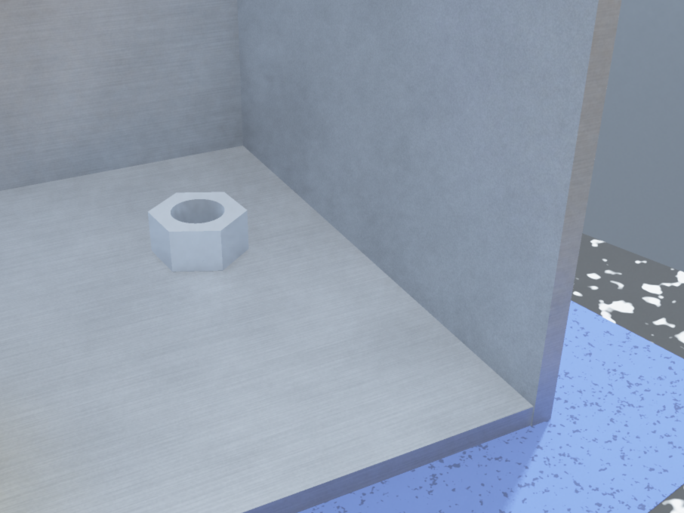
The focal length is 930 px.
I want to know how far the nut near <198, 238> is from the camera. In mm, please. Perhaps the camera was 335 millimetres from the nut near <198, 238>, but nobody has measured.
Somewhere near 337 millimetres.
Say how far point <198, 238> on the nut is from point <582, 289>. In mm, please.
It comes to 145 millimetres.
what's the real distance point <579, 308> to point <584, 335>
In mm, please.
Close to 18 millimetres.
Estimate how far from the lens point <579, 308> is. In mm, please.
It's about 340 millimetres away.
